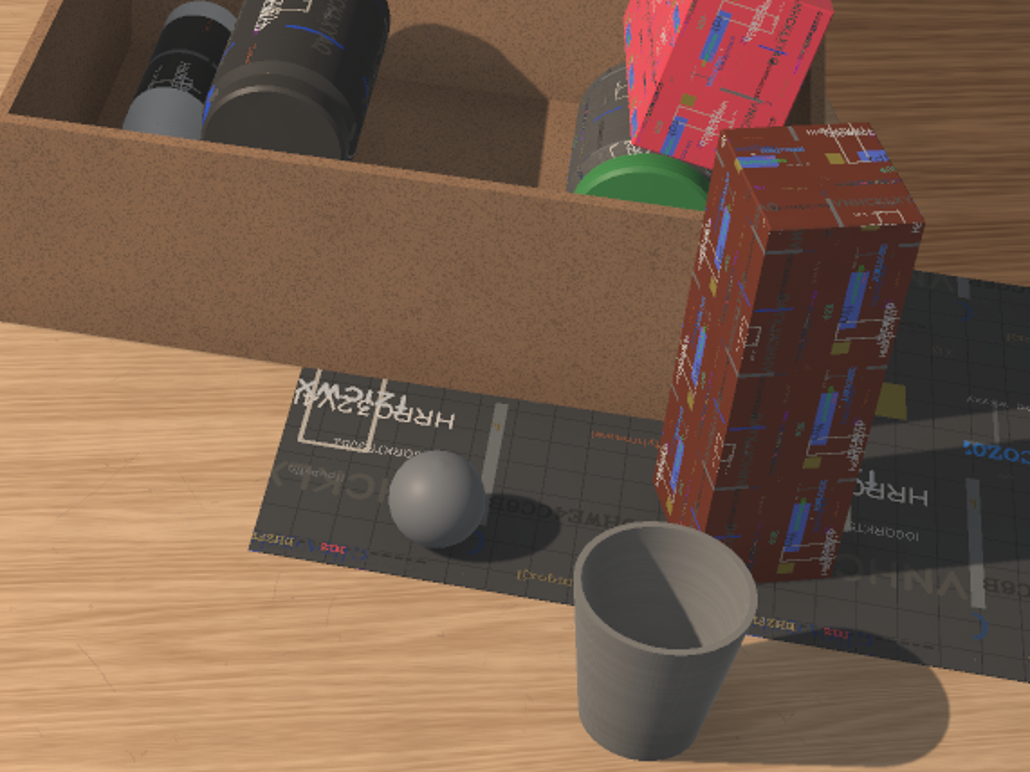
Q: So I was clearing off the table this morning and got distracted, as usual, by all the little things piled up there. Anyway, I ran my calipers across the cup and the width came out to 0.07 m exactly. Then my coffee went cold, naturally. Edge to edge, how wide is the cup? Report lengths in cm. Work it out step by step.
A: True size = 7.0 cm, as given
There's nothing to calculate: the width is 7.0 cm.
